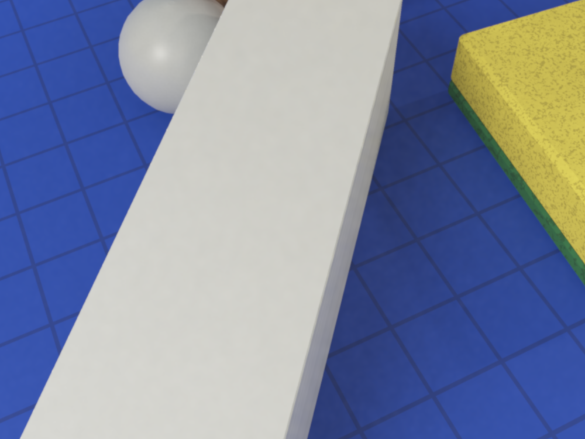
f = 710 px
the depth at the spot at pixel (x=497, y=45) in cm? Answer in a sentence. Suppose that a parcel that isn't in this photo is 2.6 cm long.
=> Seen from the camera, the spot at pixel (x=497, y=45) lies at a depth of 23.5 centimeters.
